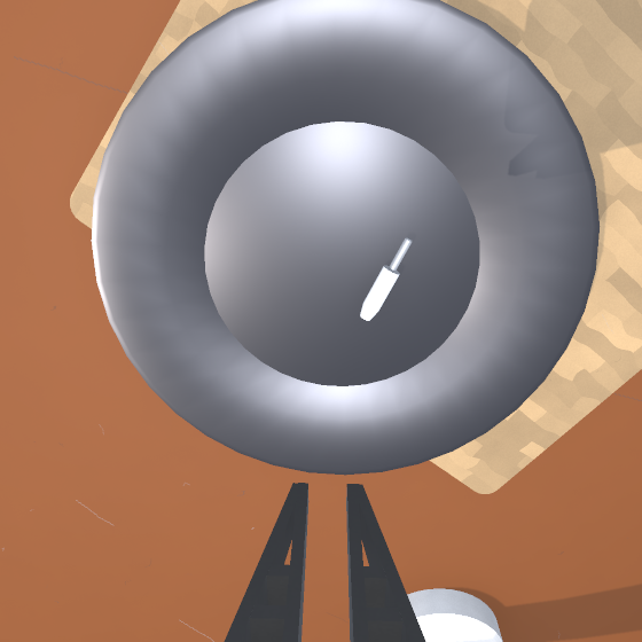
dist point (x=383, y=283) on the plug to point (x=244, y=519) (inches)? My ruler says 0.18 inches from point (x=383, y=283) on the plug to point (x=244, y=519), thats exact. I think there's been a mix-up: it looks like 7.7 inches, not 0.18 inches.
